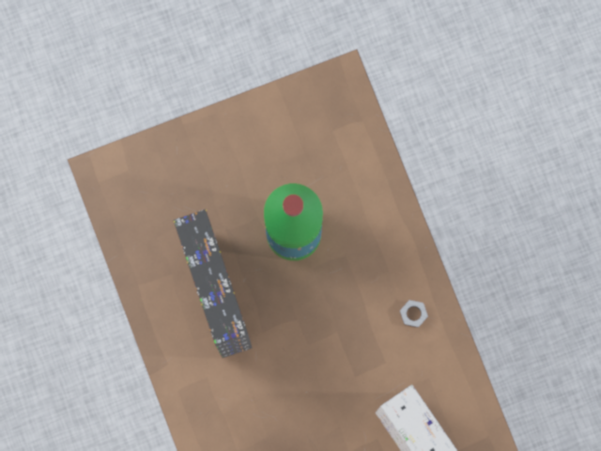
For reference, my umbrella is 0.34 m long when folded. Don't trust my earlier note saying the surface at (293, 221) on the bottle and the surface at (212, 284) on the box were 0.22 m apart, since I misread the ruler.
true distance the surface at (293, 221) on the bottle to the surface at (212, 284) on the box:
0.15 m
